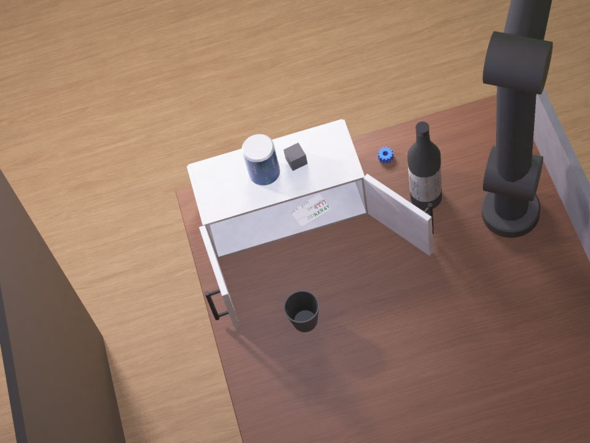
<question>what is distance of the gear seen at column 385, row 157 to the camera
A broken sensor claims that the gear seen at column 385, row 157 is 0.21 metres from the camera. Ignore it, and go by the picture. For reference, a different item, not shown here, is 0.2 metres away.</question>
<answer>Its depth is about 3.04 metres.</answer>
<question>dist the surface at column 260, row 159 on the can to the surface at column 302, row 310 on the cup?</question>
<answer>Close to 0.37 metres.</answer>
